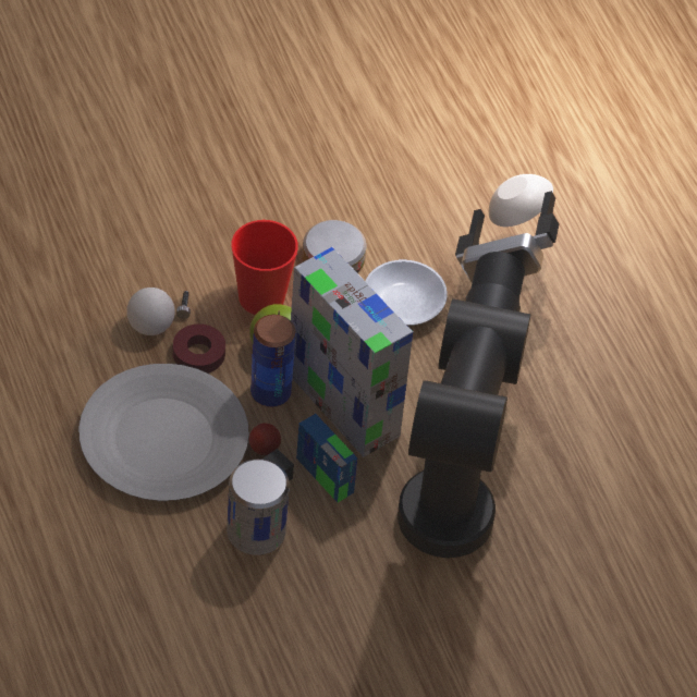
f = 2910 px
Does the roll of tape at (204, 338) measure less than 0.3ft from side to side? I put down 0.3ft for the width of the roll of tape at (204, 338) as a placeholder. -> yes
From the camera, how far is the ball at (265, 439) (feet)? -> 12.1ft
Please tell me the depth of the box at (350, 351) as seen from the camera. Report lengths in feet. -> 11.8ft
